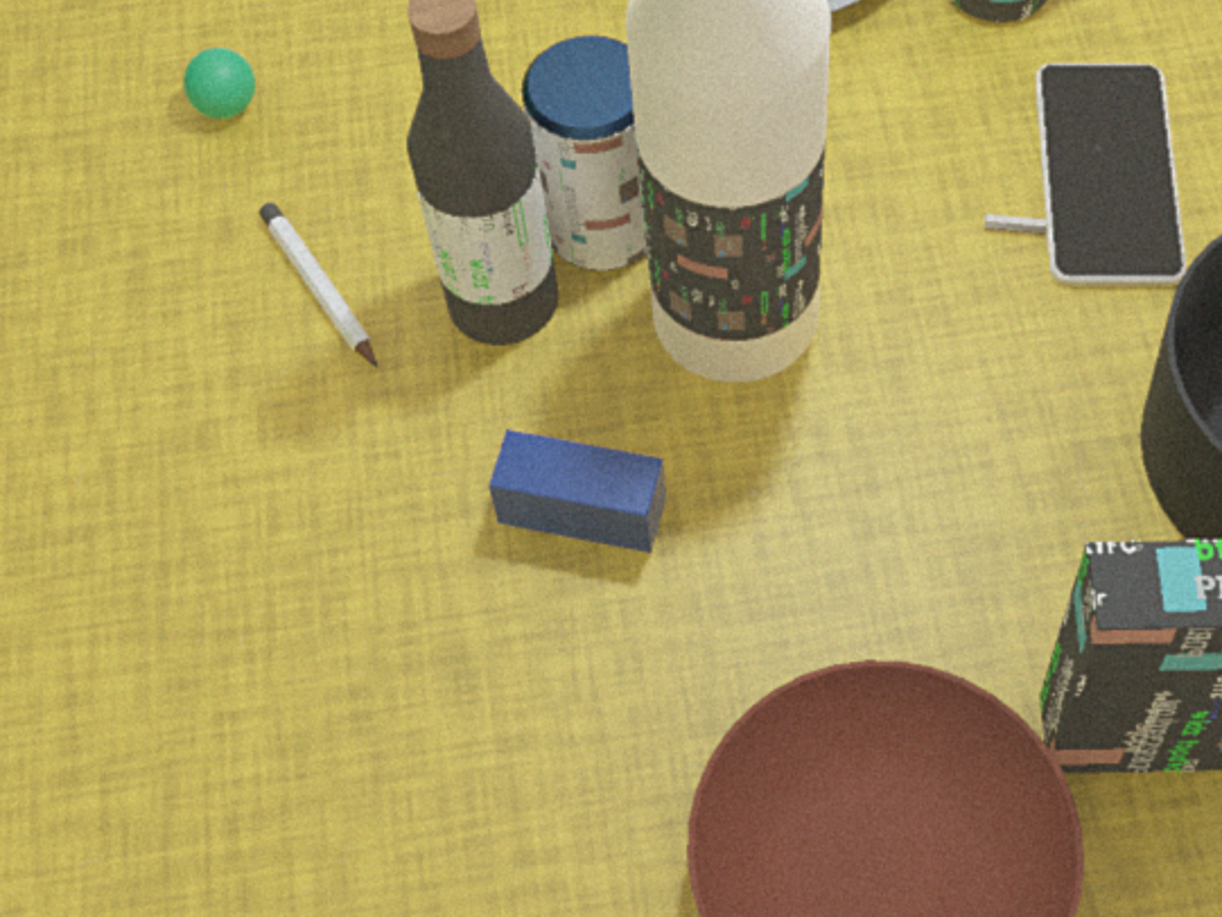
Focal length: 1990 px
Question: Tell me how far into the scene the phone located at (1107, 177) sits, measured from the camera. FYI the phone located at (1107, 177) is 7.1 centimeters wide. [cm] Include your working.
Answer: True size = 7.1 cm, as given
Edge pixels: (1044, 179), (1173, 170)
Size in the image = √((1173 - 1044)² + (179 - 170)²) = 129 px
Distance from the camera = focal length × true size / size in the image = 1990 × 7.1 / 129 = 109.5 cm
